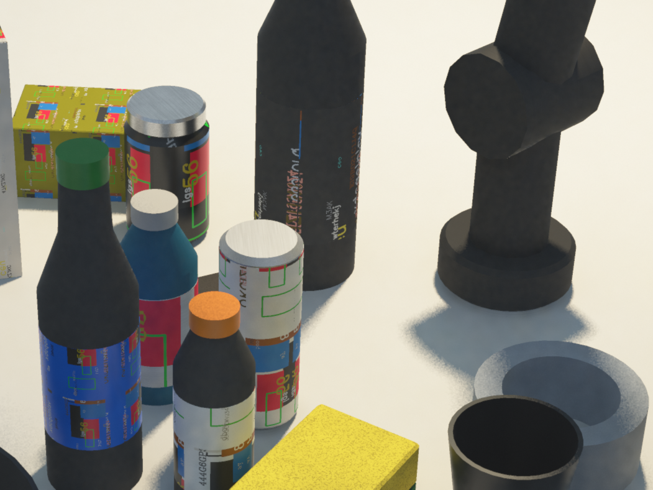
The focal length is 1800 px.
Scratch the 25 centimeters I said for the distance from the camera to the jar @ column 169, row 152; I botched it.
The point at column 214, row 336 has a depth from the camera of 104.7 centimeters.
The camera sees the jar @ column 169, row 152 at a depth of 131.1 centimeters.
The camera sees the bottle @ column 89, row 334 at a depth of 104.8 centimeters.
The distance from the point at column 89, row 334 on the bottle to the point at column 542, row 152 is 37.7 centimeters.
